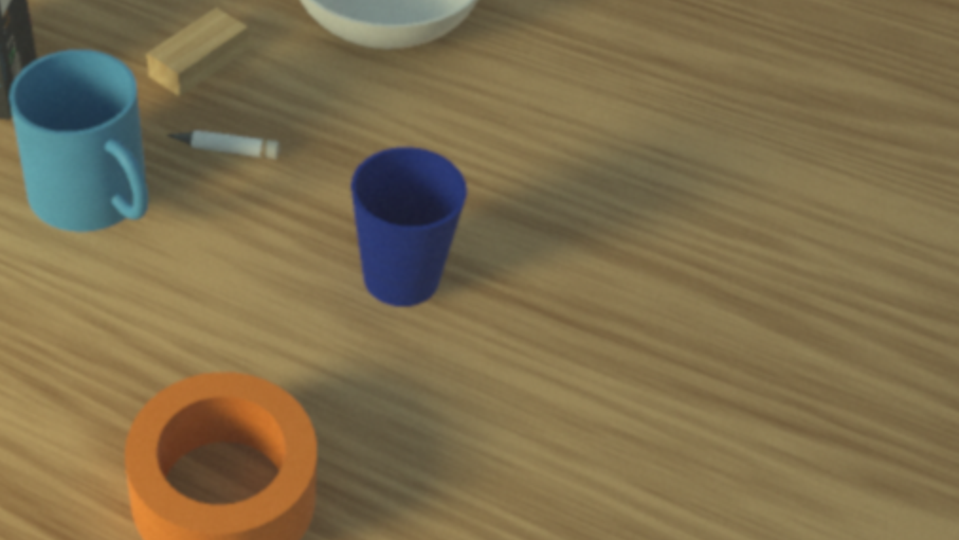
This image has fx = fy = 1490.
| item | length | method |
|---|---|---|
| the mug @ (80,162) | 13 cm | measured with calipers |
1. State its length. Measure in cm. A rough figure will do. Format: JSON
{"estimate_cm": 13}
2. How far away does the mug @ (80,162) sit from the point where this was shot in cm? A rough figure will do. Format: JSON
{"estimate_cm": 103}
